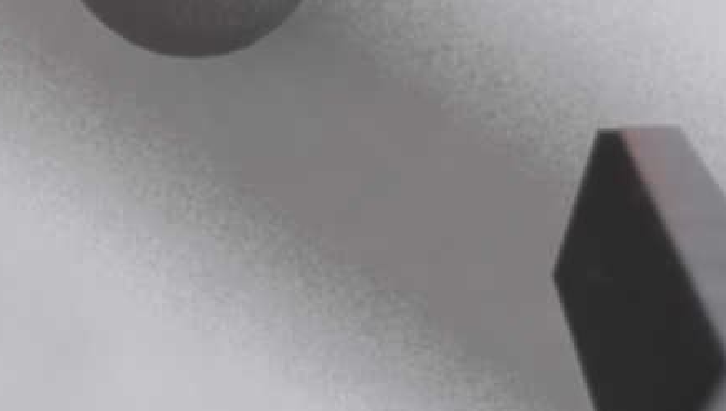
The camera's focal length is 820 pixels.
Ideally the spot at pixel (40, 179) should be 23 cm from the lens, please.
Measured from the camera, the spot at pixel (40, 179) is 17.5 cm away.
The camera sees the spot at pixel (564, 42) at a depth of 14.4 cm.
